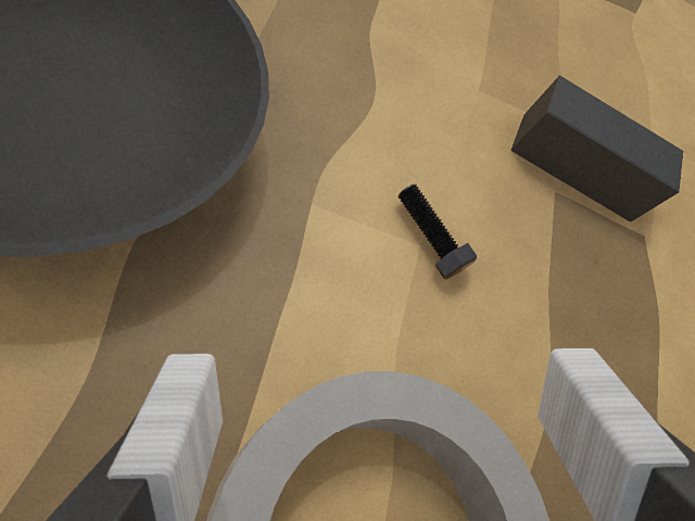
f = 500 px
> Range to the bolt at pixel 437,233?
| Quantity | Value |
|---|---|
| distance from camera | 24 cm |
24 cm
